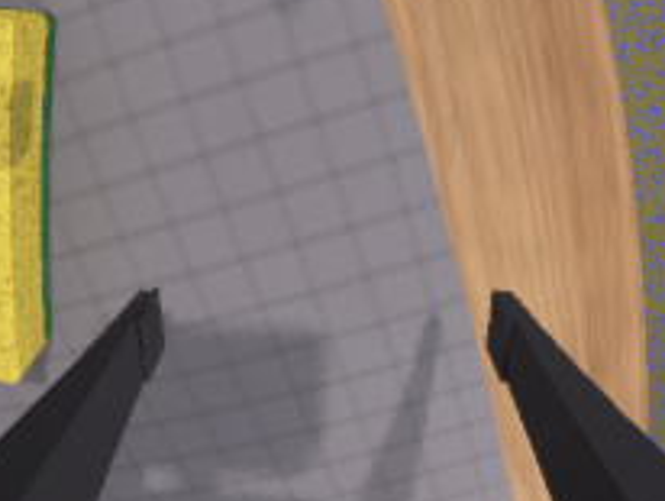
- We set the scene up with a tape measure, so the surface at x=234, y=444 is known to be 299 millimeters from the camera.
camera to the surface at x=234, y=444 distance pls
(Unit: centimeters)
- 29.9 cm
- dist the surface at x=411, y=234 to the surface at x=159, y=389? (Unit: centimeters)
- 13.3 cm
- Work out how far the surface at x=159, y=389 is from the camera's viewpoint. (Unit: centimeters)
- 28.6 cm
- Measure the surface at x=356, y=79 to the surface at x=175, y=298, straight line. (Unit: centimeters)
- 11.8 cm
